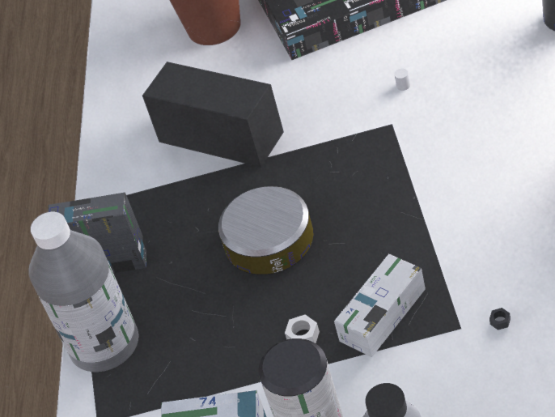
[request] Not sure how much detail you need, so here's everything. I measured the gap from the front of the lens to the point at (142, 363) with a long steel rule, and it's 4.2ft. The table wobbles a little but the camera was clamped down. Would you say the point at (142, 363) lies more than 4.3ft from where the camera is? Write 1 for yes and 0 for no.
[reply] 0
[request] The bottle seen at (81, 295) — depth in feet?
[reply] Roughly 4ft
